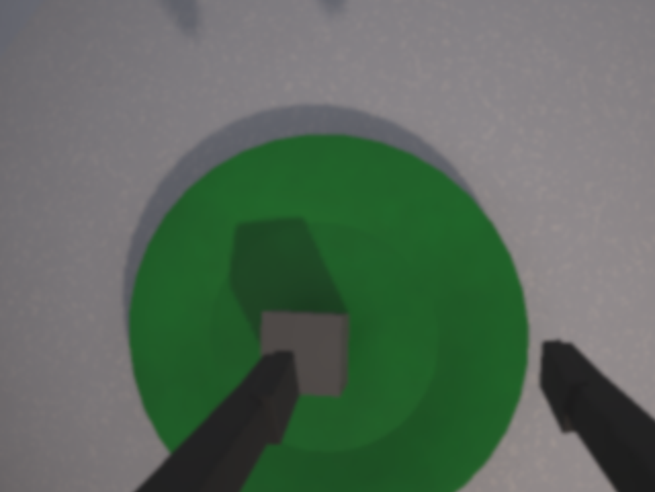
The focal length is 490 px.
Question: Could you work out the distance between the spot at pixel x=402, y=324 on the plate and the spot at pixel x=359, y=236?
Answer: I get 5.8 cm.

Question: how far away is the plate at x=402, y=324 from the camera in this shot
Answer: I'd say 28.4 cm.

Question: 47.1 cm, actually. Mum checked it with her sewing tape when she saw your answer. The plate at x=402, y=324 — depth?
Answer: I'll go with the given 47.1 cm.

